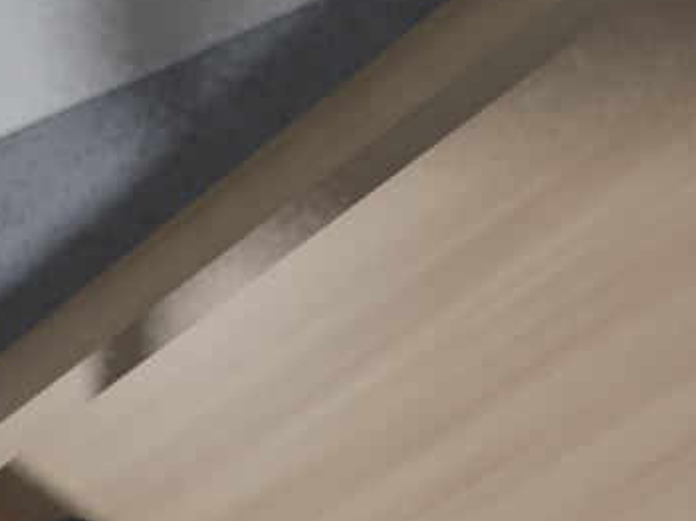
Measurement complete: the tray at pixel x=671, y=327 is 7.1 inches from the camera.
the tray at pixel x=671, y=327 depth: 7.1 inches
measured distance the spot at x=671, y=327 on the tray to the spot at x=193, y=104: 4.1 inches
